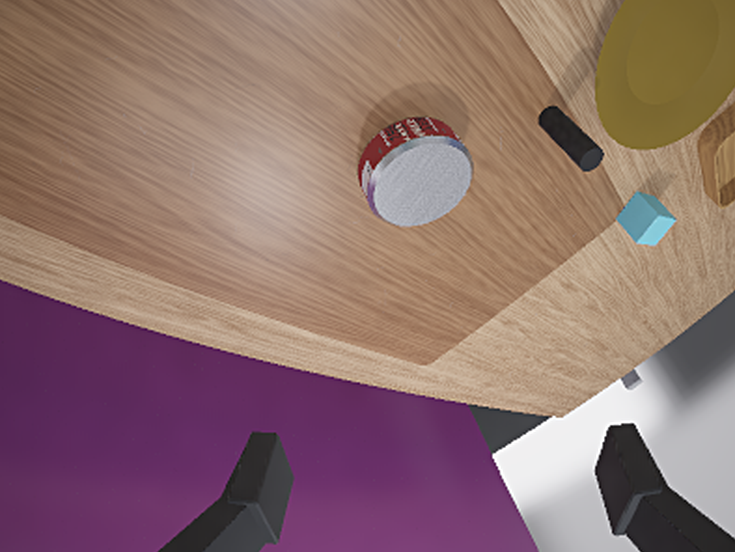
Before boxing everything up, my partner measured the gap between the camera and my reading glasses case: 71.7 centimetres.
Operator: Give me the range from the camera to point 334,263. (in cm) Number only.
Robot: 42.9
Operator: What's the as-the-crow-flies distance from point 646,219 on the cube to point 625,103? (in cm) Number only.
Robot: 16.4
